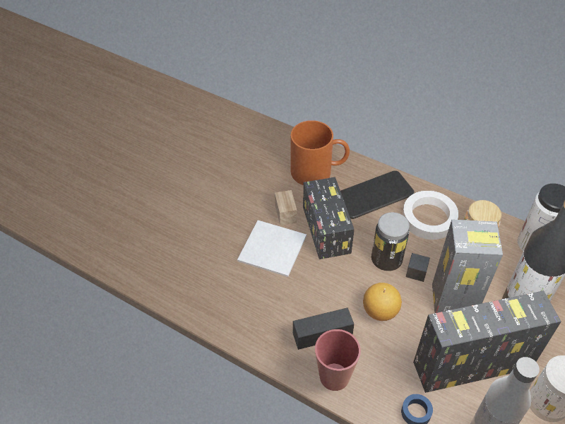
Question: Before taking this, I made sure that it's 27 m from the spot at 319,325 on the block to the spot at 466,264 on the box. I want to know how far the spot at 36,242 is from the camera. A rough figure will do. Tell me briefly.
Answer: Around 132cm.

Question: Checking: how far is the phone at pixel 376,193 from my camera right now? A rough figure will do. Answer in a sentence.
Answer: The depth is 138cm.

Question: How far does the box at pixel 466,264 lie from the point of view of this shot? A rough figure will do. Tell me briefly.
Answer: 107cm.

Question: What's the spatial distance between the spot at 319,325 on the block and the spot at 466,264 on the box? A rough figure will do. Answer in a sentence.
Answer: 27 m can't be right. It looks like about 27cm.

